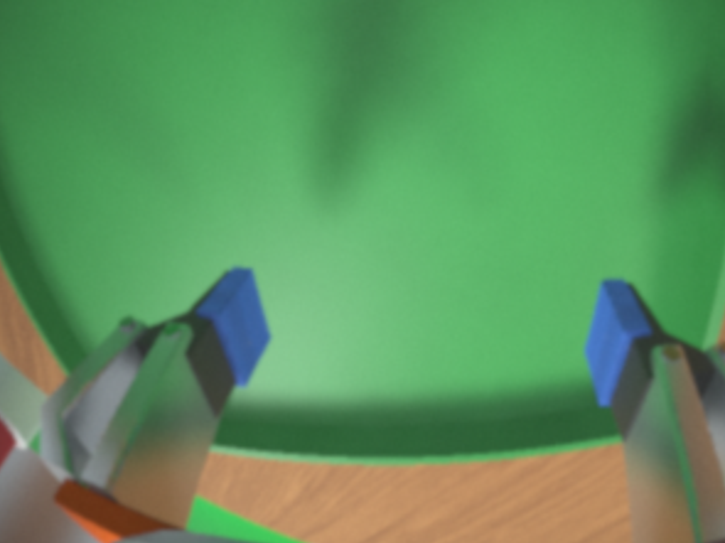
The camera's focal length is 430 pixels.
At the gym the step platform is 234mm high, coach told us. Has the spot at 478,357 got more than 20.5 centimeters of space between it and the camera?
Nope
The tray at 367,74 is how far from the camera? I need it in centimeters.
11 centimeters
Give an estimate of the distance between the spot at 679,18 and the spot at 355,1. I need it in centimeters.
9.2 centimeters
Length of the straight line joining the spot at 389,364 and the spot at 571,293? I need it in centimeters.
7.4 centimeters
